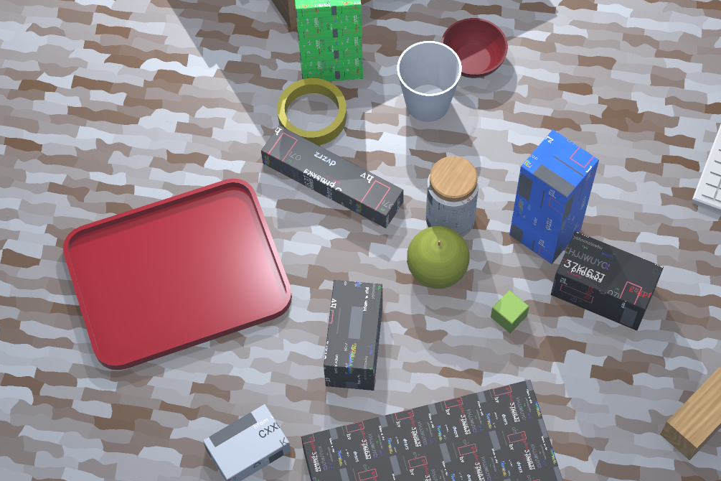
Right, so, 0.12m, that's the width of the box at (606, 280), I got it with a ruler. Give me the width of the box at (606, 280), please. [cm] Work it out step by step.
Real size = 12.0 cm, as given
So the width is 12.0 cm.
